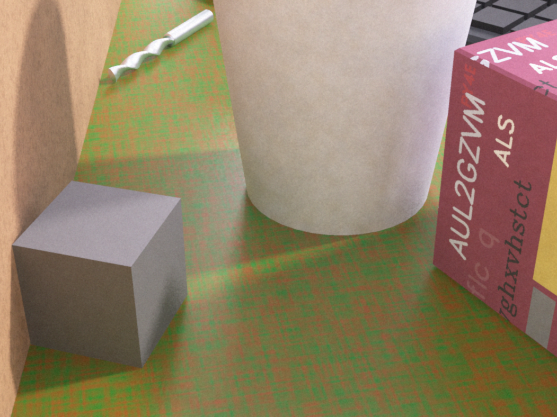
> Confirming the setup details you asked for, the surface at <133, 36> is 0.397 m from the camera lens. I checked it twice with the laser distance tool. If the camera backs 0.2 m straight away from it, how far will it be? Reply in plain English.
That comes to 0.597 m.
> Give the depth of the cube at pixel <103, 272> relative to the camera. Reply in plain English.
Depth: 0.214 m.
